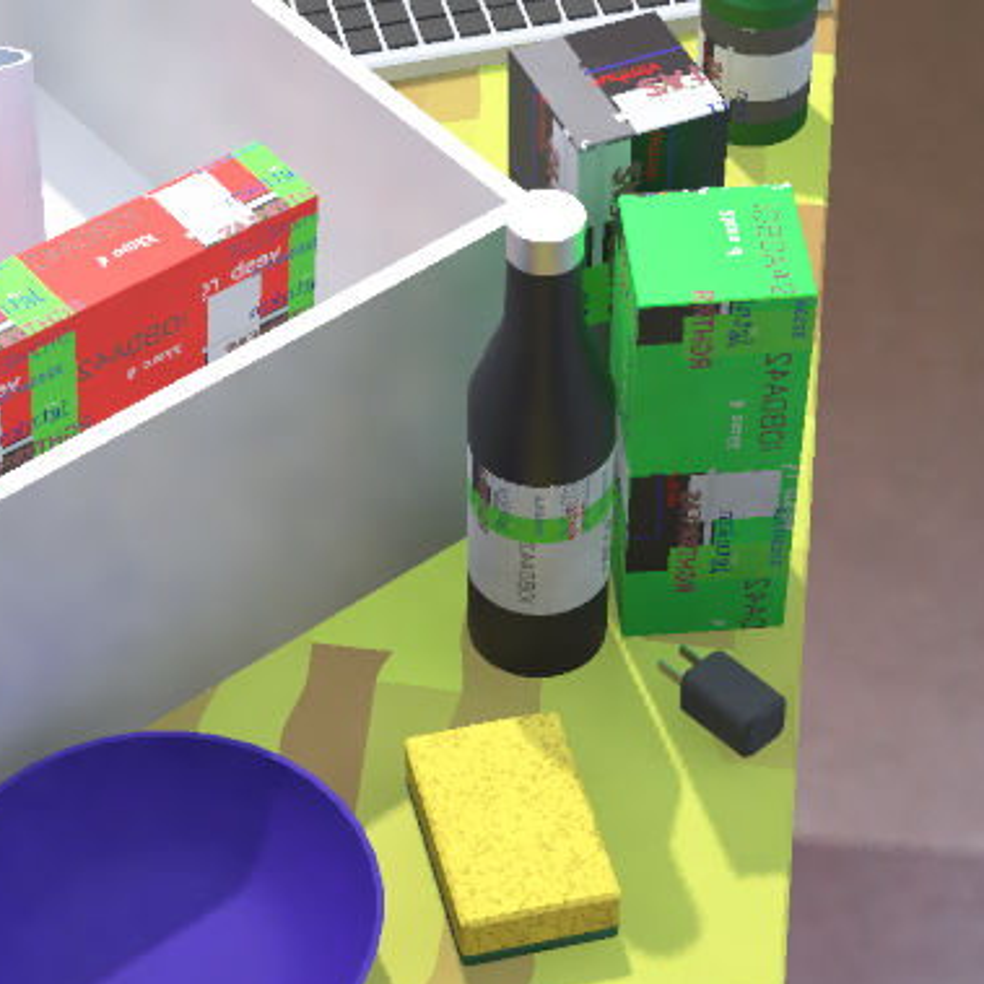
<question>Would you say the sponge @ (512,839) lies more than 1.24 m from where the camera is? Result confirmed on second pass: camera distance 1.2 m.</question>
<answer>No.</answer>
